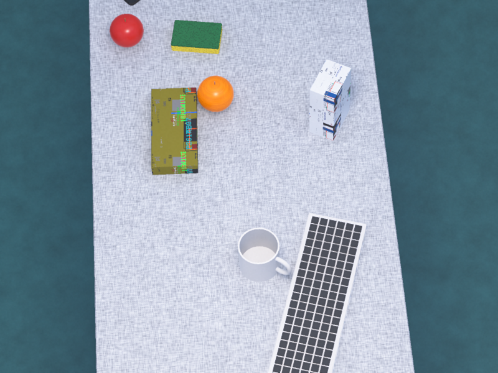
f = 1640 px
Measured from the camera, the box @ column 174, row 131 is 3.7 m away.
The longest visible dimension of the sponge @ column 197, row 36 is 0.1 m.
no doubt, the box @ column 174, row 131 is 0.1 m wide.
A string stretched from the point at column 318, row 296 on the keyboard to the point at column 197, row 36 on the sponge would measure 0.7 m.
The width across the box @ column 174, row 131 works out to 0.1 m.
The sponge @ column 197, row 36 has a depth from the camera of 3.7 m.
